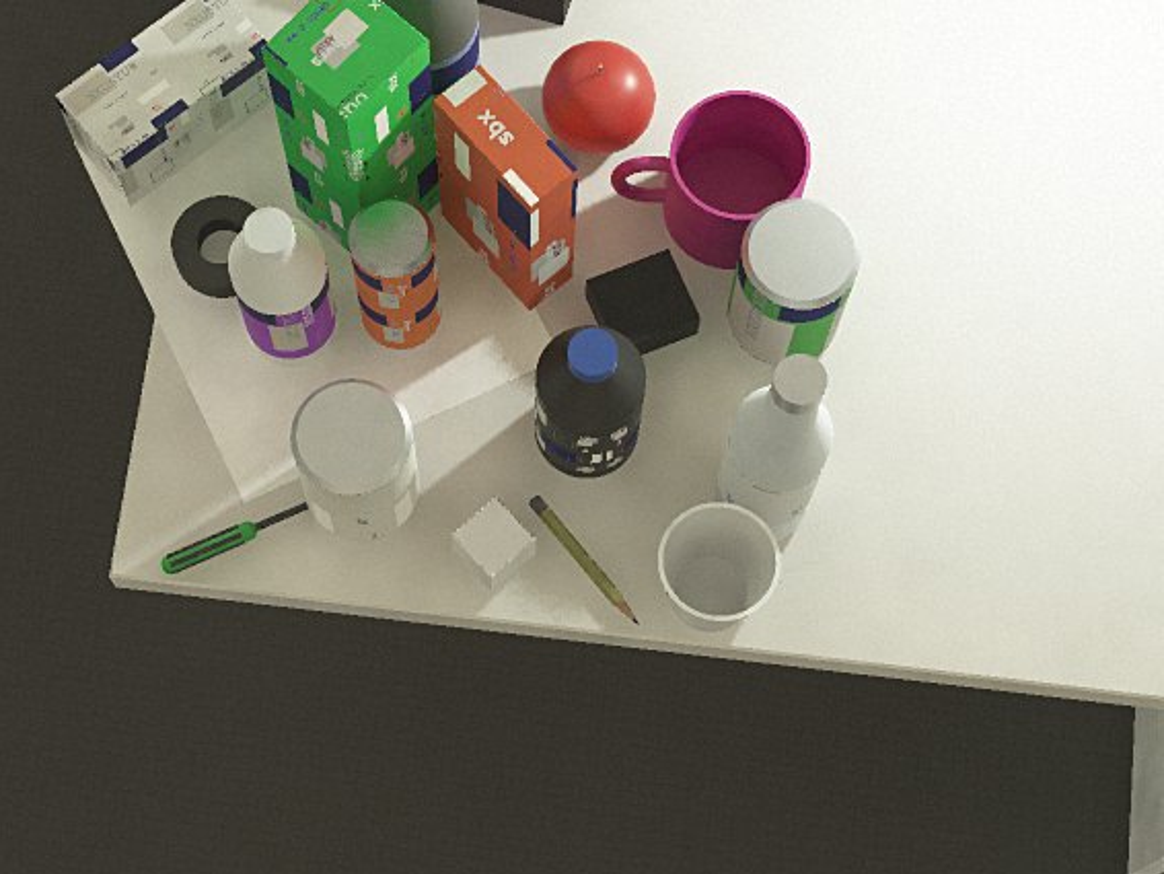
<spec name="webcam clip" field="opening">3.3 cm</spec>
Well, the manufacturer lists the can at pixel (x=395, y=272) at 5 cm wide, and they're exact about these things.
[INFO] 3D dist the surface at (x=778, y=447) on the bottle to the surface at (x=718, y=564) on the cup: 16 cm.
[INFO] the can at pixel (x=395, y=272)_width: 5 cm.
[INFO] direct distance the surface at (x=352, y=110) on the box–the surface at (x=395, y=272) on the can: 11 cm.
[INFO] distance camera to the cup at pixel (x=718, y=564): 148 cm.
